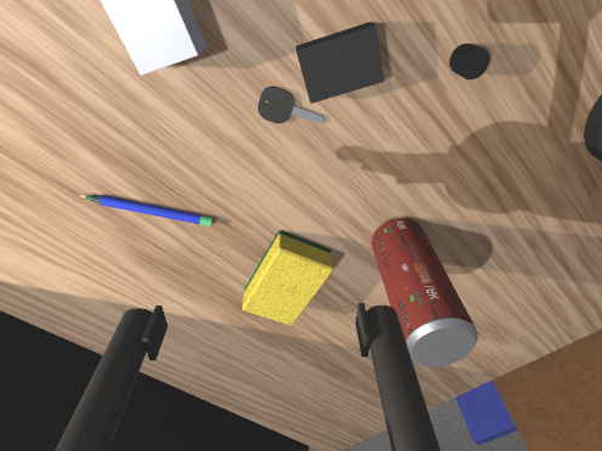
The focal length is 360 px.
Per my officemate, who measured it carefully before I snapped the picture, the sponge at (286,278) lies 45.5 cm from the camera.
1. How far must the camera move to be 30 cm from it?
15.5 cm
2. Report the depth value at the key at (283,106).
approximately 36.9 cm
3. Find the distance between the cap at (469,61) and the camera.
approximately 33.1 cm
